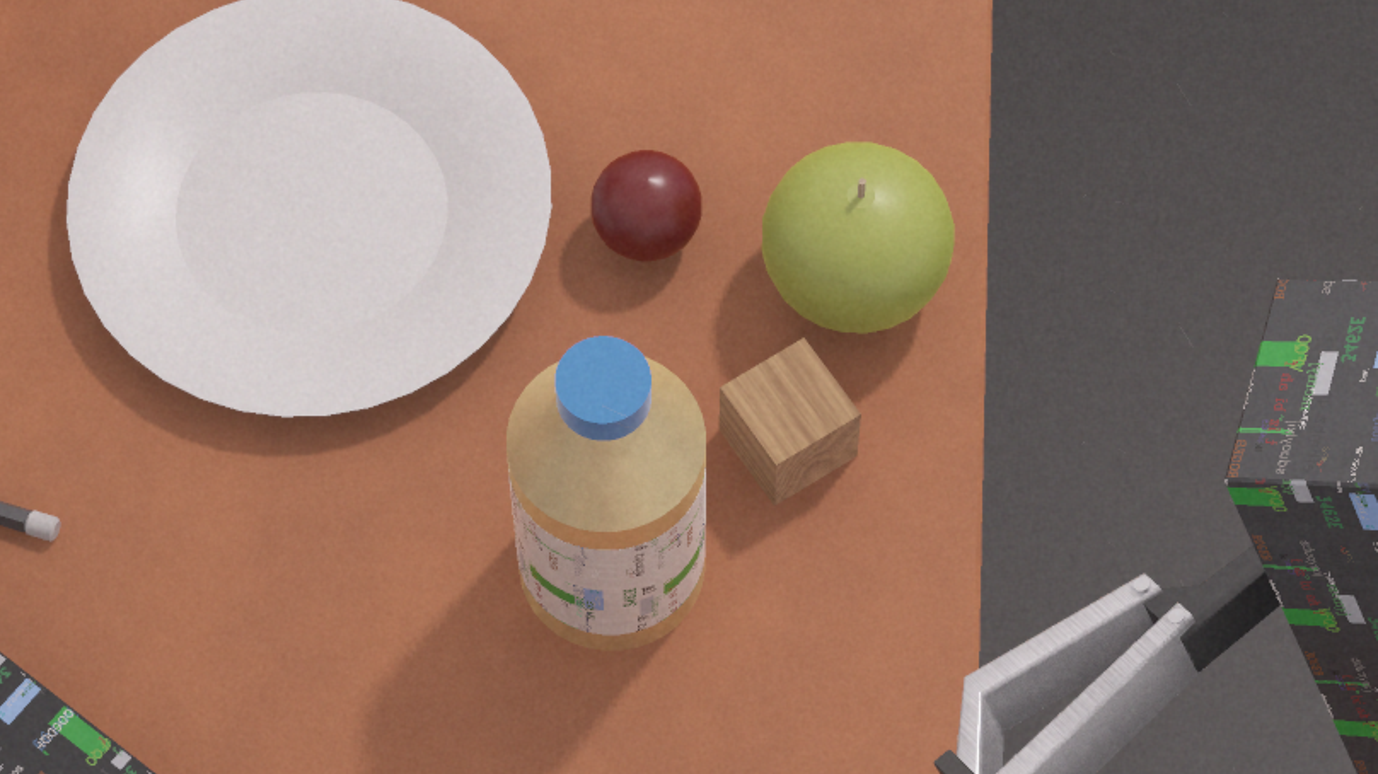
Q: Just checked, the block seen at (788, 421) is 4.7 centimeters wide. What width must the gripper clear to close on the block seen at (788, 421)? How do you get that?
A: Actual span = 4.7 cm (your figure)
Answer: 4.7 cm
